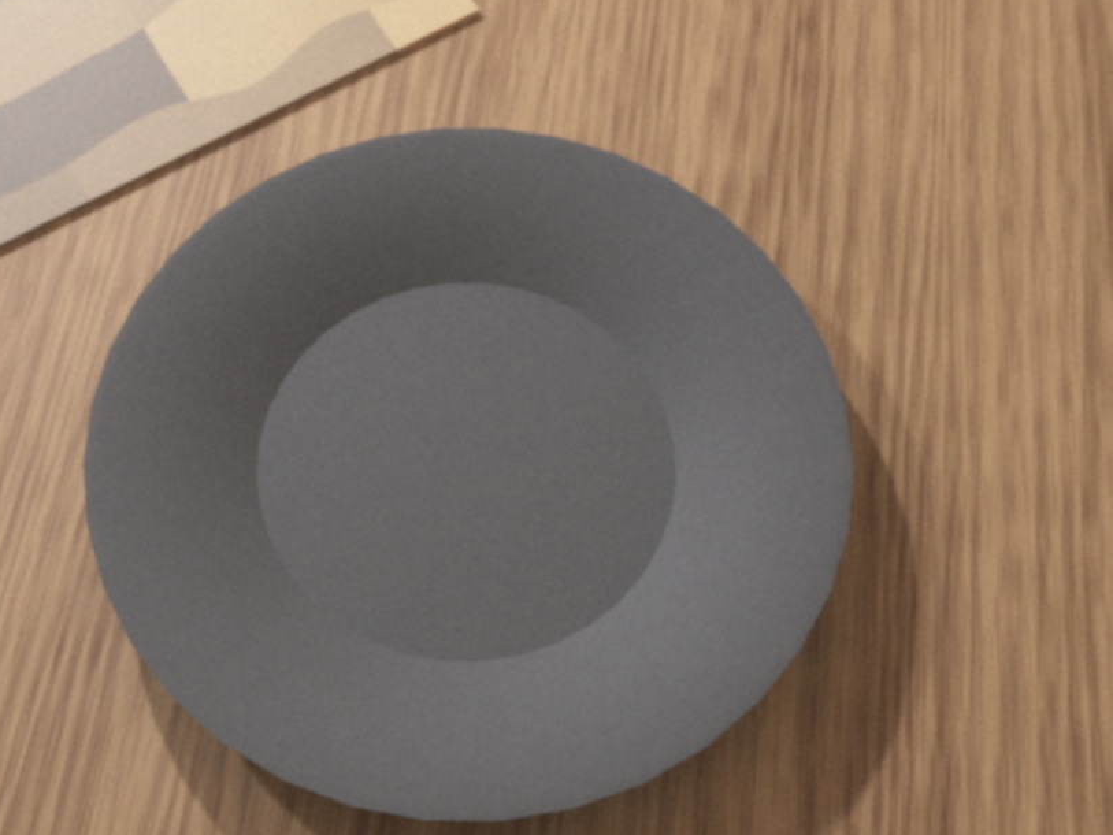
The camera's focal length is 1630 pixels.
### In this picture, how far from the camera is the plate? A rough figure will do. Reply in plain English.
Depth: 0.36 m.

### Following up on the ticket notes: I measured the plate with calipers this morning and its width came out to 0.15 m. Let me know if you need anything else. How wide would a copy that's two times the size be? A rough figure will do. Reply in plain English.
It works out to 0.3 m.

